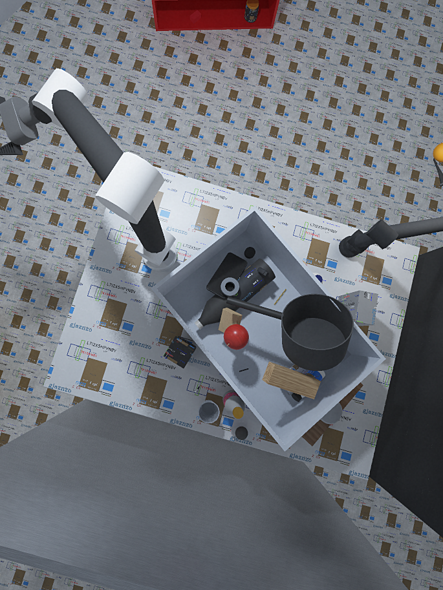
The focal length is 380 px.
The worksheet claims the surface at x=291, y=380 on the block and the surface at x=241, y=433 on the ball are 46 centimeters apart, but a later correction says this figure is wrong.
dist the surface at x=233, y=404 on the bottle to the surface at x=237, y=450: 81 centimeters
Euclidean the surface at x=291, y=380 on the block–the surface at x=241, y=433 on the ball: 29 centimeters
